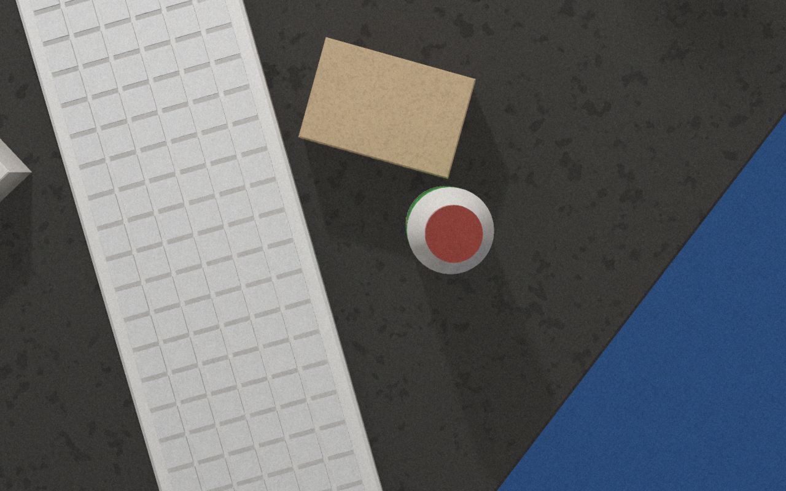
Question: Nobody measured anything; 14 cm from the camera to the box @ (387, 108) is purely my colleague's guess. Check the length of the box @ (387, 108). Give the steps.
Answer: Distance ≈ 80.8 cm
Endpoints: (312, 87), (461, 129)
Size in the image = √((461 − 312)² + (129 − 87)²) = 155 px
Focal length ≈ 1410 px
True size = distance × size in the image ÷ focal length = 80.8 × 155 ÷ 1410 = 8.9 cm
